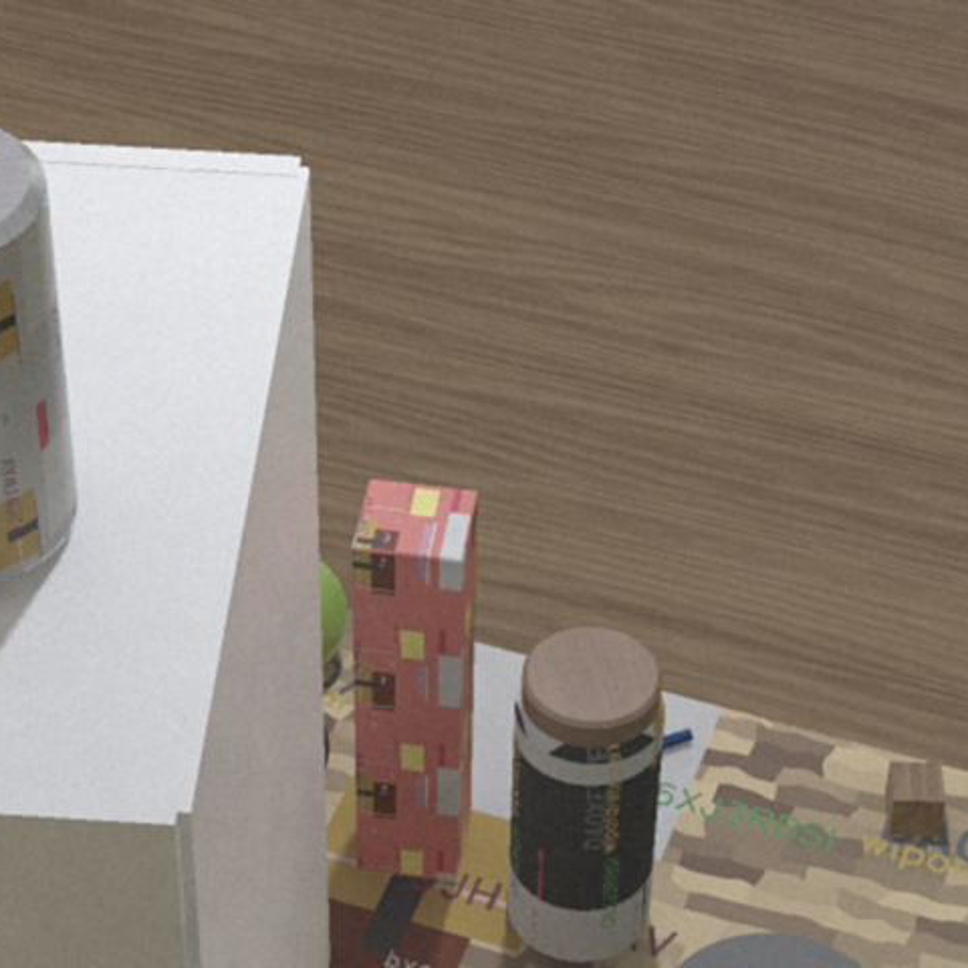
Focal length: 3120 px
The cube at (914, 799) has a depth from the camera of 4.4 ft.
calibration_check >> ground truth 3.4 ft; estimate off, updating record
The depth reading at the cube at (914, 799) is 3.4 ft.
